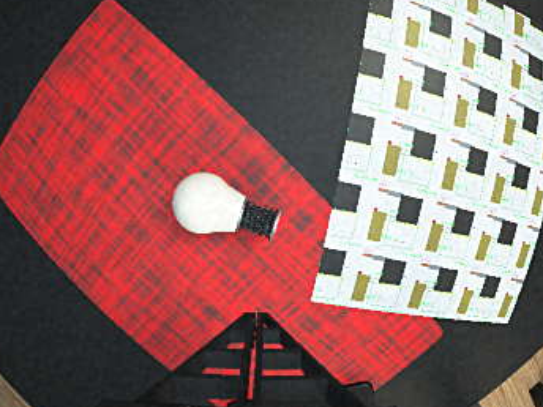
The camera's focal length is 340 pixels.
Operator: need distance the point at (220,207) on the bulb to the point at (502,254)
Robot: 252 mm
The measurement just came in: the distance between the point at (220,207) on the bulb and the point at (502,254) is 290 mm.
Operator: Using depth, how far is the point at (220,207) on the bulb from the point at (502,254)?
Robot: 290 mm
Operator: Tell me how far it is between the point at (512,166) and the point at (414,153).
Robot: 115 mm
